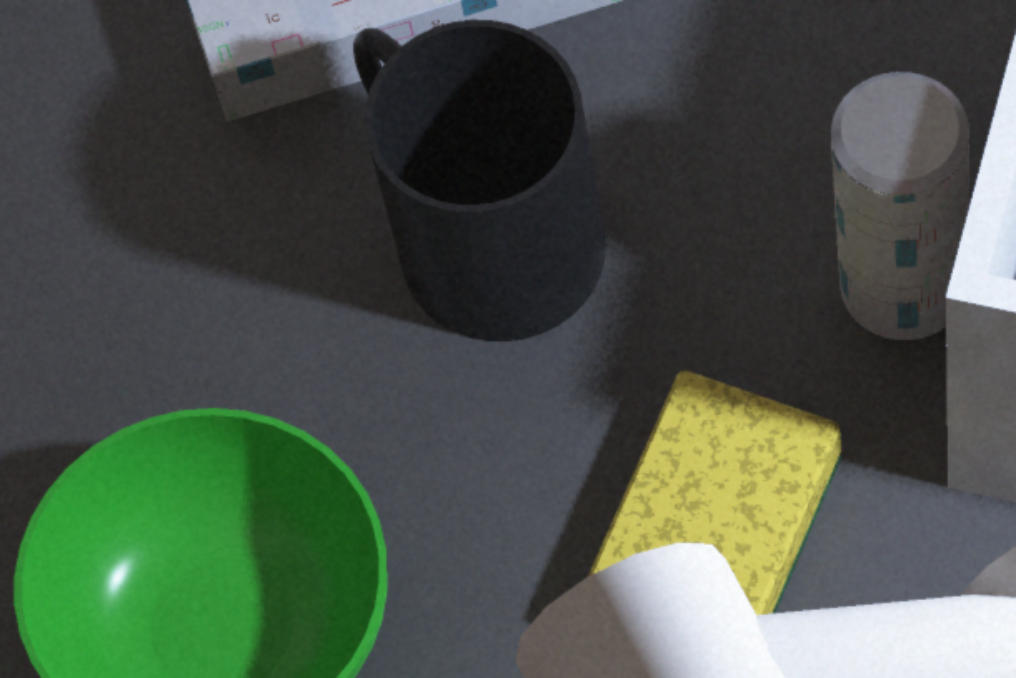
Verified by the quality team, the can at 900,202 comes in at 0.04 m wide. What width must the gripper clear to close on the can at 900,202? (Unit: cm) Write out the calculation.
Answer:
Real size = 4.0 cm (as stated)
There's nothing to calculate: the width is 4.0 cm.
